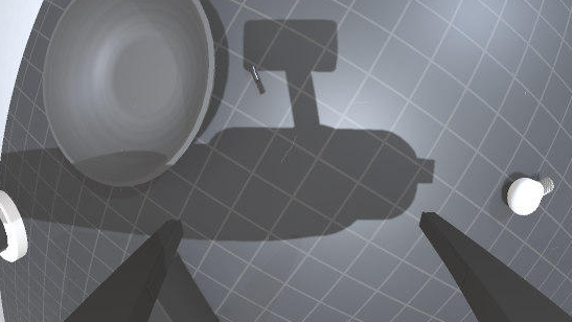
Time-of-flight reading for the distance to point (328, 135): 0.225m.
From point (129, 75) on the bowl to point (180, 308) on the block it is 0.209m.
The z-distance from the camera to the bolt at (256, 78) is 0.217m.
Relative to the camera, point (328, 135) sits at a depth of 0.225m.
